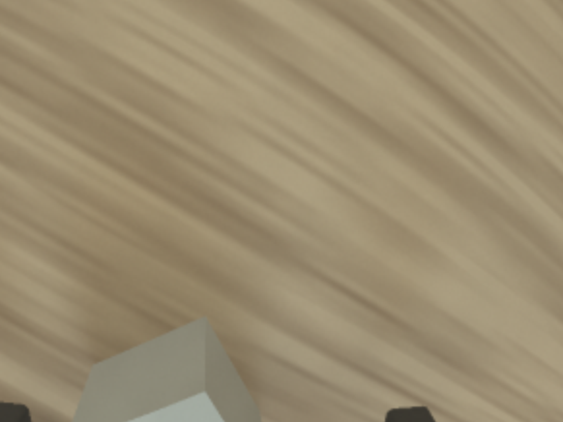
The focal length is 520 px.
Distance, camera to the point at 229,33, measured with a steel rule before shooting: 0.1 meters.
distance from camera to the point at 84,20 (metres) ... 0.09
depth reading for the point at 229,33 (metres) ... 0.1
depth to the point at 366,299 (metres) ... 0.12
